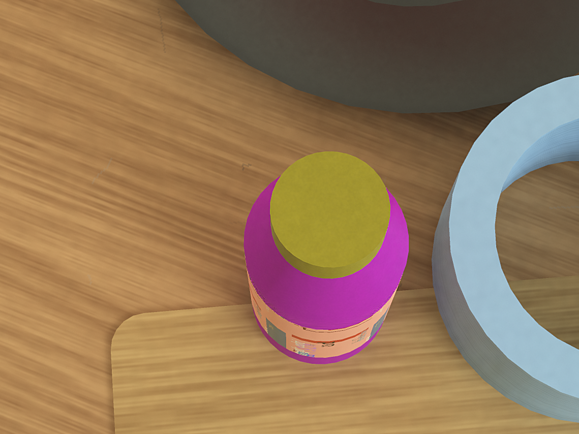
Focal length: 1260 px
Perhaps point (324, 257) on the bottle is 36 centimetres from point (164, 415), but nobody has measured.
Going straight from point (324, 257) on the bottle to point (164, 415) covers 12.4 centimetres.
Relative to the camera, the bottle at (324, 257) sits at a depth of 31.1 centimetres.
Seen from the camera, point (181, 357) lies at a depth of 41.6 centimetres.
